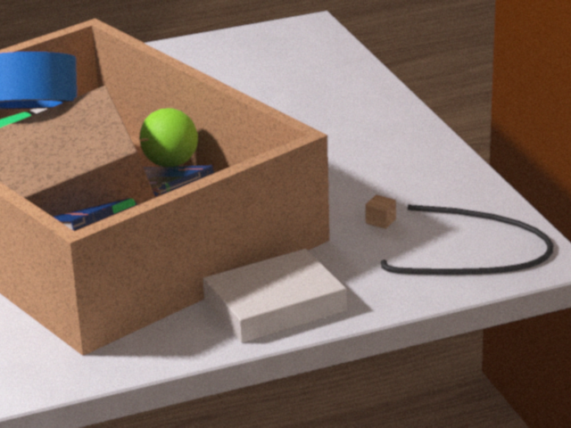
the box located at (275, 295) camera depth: 5 ft
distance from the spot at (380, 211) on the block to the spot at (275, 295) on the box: 0.6 ft
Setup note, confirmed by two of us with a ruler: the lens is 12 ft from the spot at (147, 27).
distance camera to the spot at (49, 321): 4.8 ft
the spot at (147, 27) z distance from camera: 12 ft
